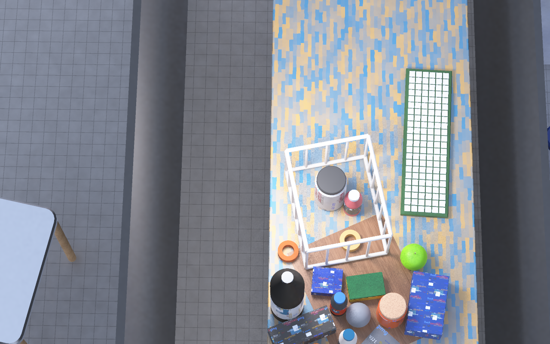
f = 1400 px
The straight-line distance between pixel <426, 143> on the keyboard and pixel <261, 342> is 3.5 feet.
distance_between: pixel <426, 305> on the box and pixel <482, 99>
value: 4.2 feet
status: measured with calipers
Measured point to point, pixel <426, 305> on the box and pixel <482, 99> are 4.2 feet apart.
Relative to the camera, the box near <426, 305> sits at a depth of 12.5 feet.
